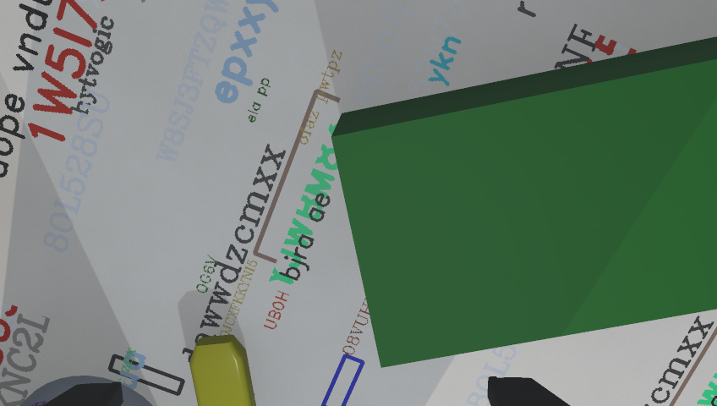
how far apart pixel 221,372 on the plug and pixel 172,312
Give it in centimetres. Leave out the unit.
2.6
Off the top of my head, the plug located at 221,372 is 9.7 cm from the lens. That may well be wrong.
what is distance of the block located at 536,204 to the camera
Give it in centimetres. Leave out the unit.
13.7
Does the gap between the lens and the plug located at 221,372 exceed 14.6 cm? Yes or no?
Yes
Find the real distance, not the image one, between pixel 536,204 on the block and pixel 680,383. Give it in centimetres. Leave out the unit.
11.5
